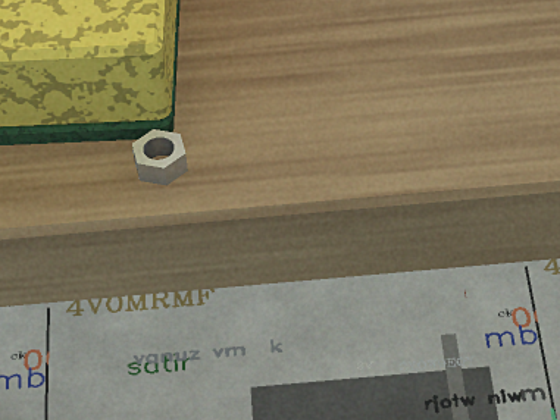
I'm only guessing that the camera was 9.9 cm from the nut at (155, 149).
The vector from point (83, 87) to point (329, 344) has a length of 107.4 cm.
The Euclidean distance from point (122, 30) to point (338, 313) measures 109.7 cm.
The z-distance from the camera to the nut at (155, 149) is 53.8 cm.
